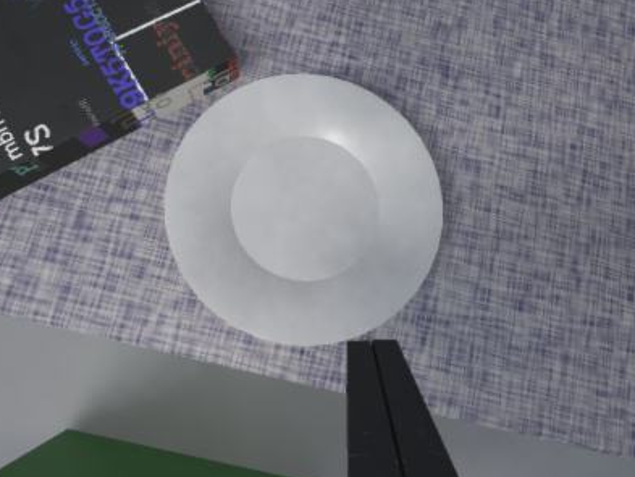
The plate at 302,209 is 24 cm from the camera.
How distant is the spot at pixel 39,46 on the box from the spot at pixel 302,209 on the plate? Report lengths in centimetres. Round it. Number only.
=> 16
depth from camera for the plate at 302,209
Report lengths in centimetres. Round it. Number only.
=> 24
